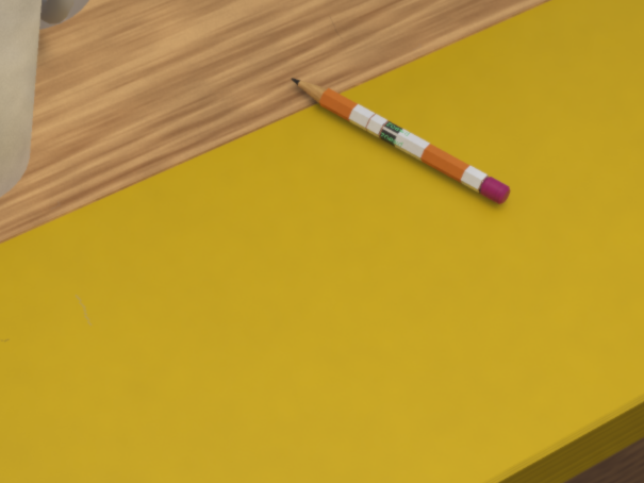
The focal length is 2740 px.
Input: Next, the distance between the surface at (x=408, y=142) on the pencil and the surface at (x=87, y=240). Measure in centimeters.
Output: 13.6 cm
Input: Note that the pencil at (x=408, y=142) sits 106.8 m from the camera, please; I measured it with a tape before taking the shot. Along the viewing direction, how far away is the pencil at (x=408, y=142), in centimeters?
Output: 106.8 m can't be right. It looks like about 106.8 cm.
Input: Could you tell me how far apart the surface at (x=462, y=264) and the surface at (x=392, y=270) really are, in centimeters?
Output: 2.8 cm
